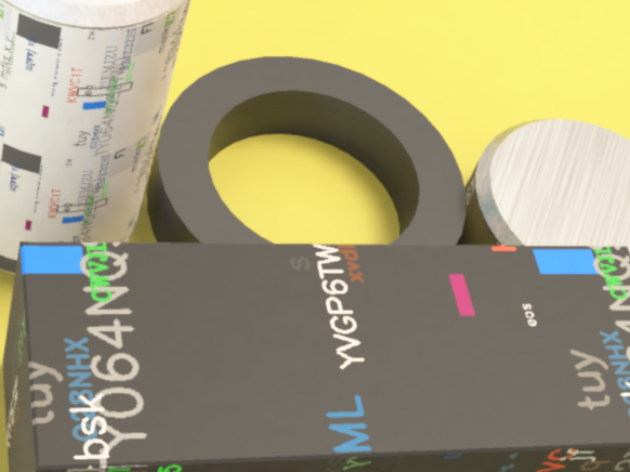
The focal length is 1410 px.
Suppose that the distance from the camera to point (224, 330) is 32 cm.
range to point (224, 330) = 32 cm
